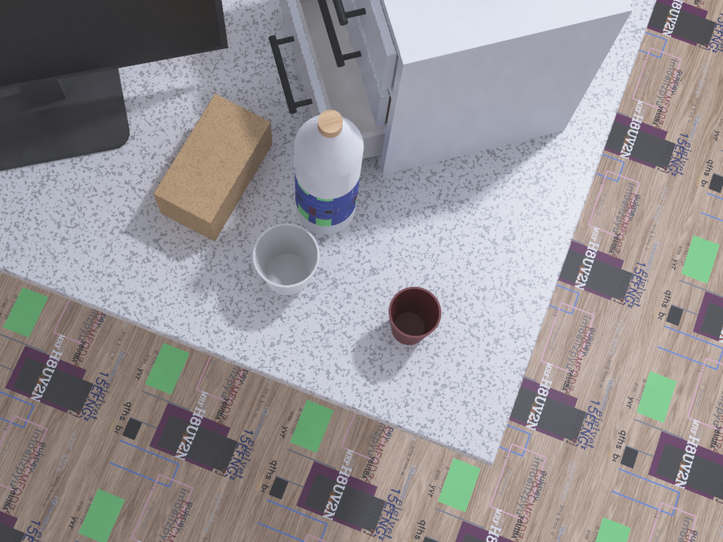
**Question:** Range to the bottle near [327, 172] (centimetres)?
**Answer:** about 141cm

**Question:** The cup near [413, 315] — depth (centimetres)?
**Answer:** about 161cm

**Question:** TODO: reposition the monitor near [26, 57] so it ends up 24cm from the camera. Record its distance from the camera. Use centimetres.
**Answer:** about 151cm

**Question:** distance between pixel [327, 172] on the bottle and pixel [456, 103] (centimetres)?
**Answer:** about 20cm

